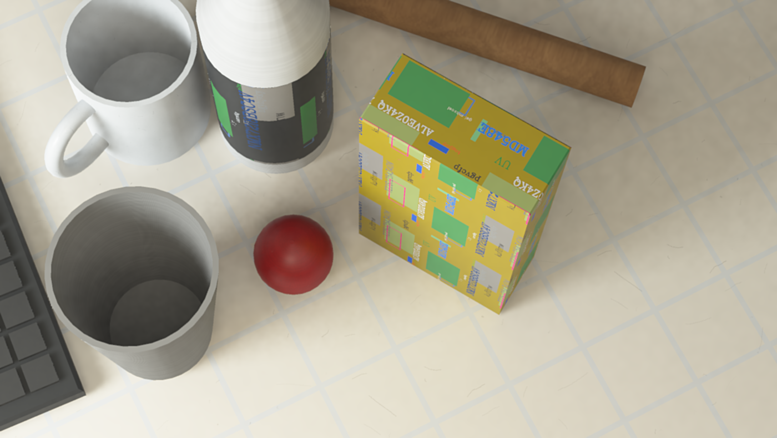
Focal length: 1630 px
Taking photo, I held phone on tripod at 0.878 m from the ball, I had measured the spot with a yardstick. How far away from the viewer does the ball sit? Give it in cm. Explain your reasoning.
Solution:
Depth = 87.8 cm (as stated)
No estimate is needed, so the answer is 87.8 cm.
